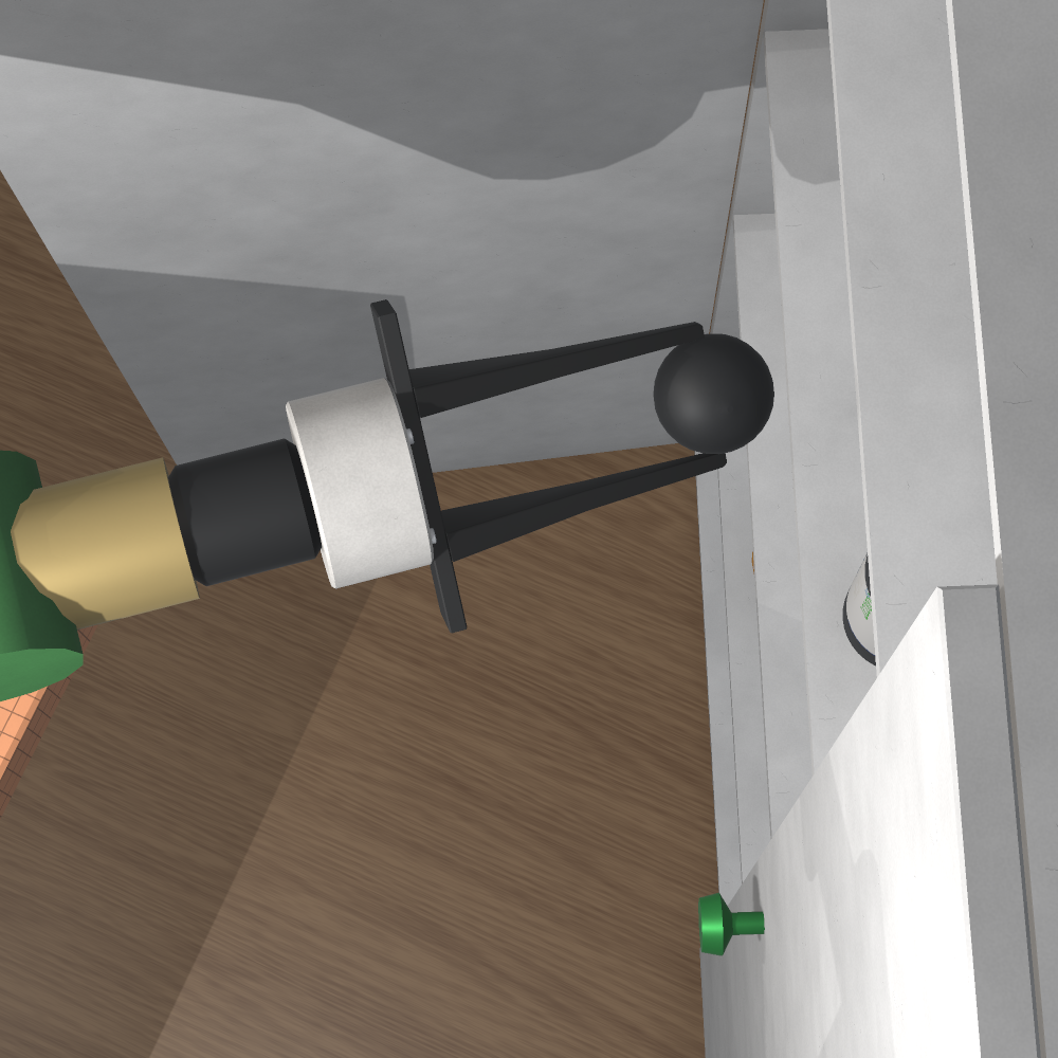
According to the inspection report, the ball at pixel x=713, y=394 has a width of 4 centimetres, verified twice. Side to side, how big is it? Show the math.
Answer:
Physical span = 4.0 cm (as stated)
So the width is 4.0 cm.
